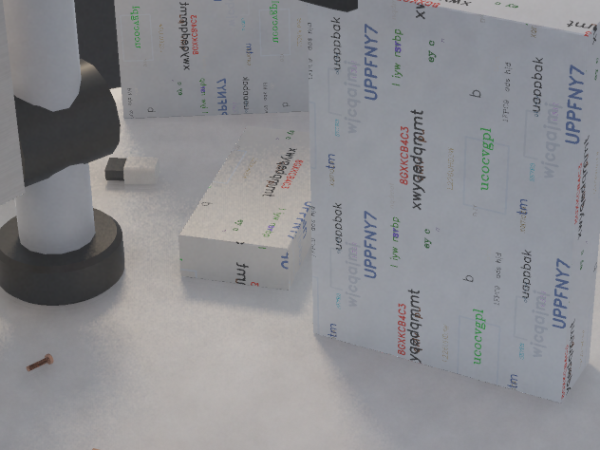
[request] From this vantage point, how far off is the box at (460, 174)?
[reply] about 45.7 in
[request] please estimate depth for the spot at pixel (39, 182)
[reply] about 50.9 in
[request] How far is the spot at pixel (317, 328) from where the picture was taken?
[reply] about 50.6 in
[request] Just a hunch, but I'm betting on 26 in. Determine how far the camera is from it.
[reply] about 50.6 in
